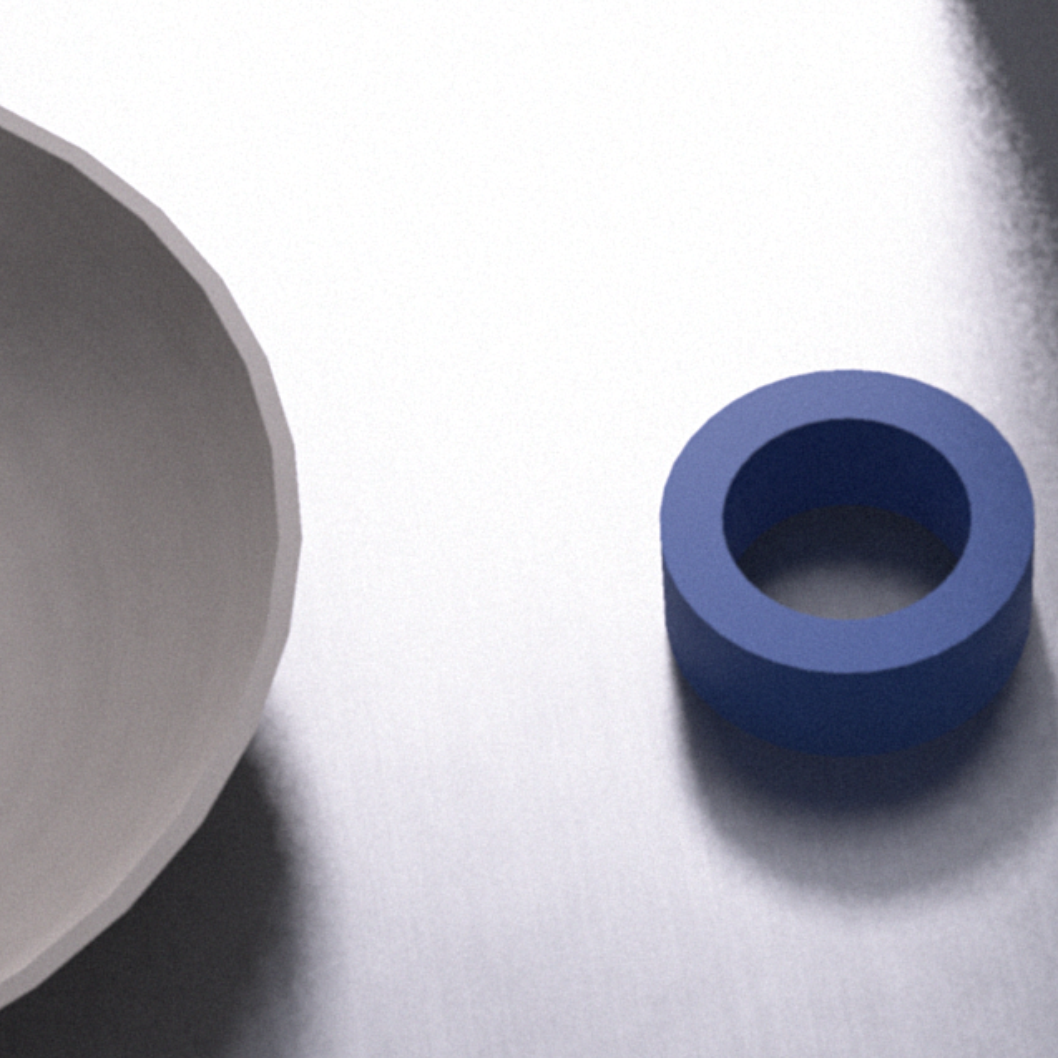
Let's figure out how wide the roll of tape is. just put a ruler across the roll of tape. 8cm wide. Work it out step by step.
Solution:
True size ~ 8.0 cm, as given
Answer: 8.0 cm
